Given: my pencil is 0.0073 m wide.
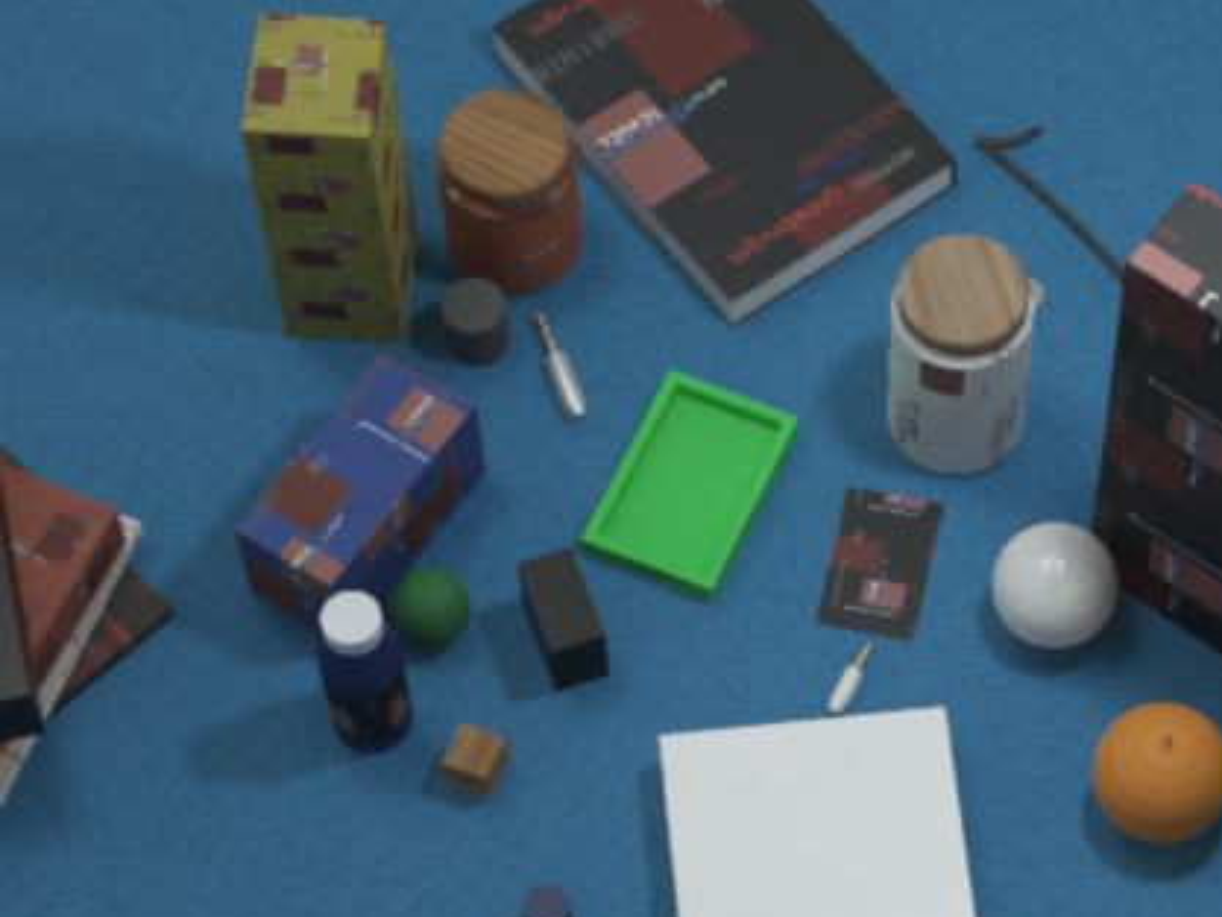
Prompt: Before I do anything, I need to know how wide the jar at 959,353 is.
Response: 0.07 m

